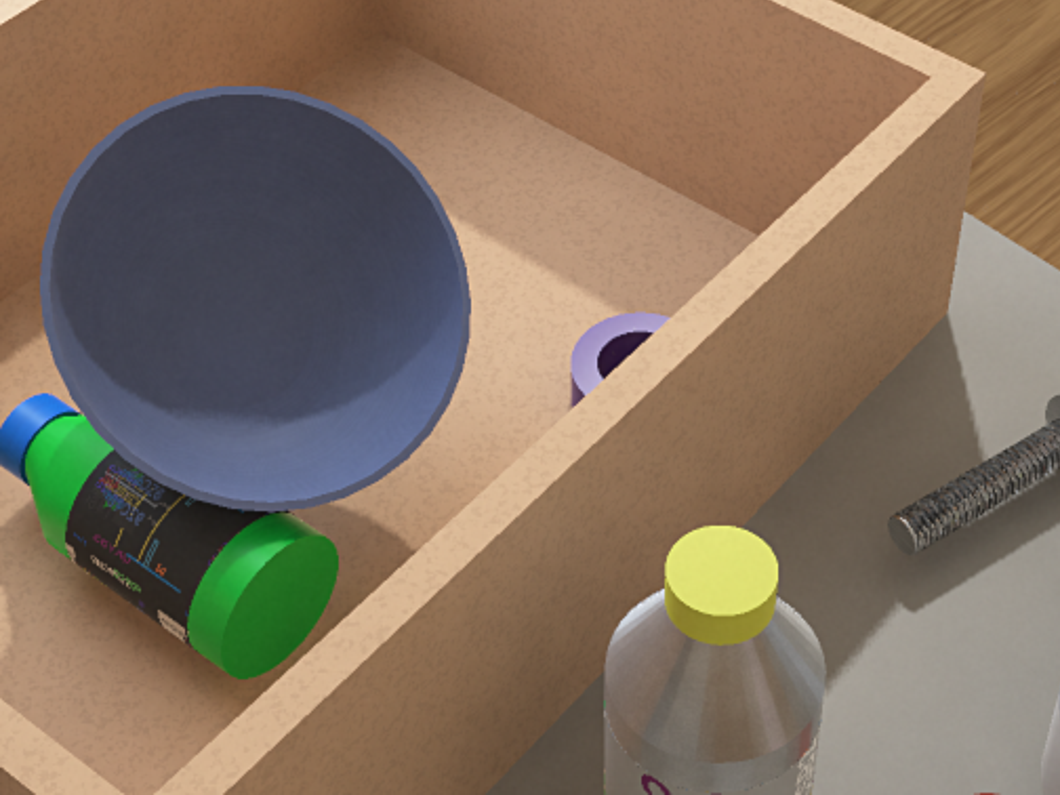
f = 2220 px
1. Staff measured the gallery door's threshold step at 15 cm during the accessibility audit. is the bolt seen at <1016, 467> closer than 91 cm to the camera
yes
